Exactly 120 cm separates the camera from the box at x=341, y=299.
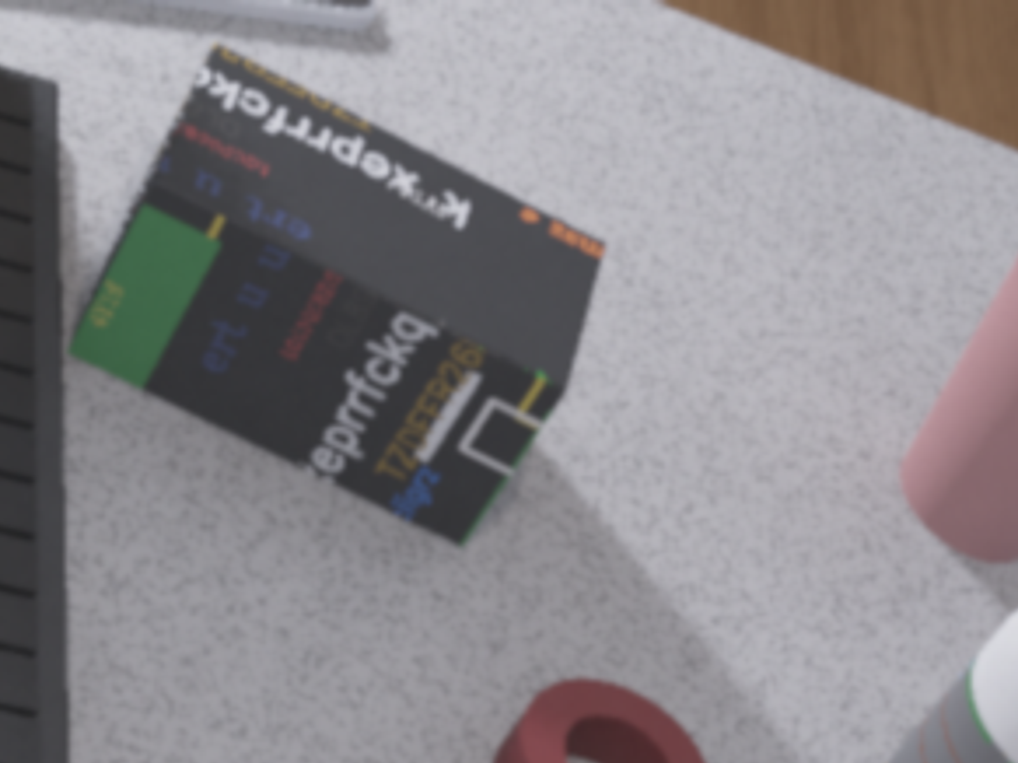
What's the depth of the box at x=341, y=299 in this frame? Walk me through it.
Depth ≈ 120.0 cm (as stated)
Answer: 120.0 cm
